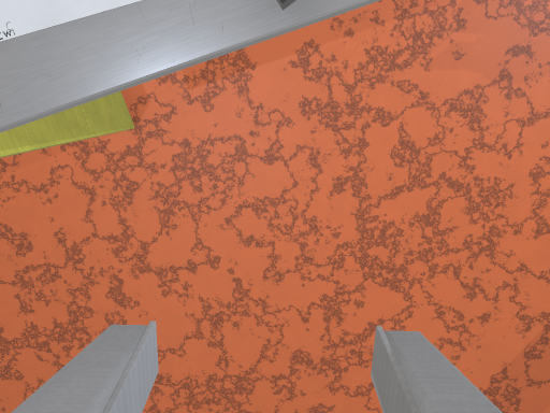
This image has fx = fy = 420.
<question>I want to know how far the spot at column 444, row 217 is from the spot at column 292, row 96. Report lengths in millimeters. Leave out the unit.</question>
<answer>530</answer>
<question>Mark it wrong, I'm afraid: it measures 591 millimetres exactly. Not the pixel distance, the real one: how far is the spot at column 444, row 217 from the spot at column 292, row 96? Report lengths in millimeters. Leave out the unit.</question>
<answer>591</answer>
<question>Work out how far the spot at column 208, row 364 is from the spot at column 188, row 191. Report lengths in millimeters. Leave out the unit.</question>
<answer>611</answer>
